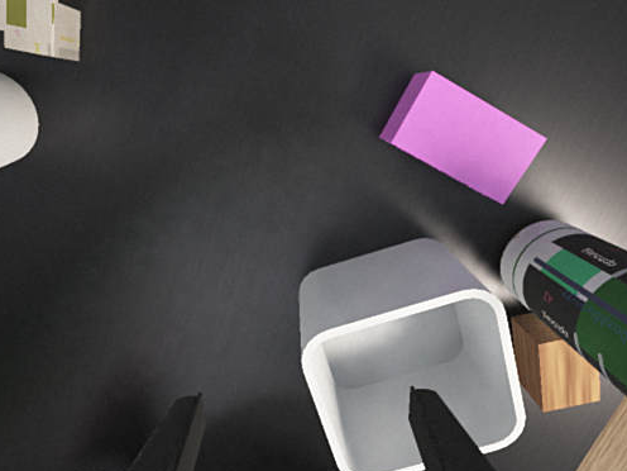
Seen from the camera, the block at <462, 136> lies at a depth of 208 millimeters.
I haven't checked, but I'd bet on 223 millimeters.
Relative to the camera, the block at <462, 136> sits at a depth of 208 millimeters.
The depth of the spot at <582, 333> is 188 millimeters.
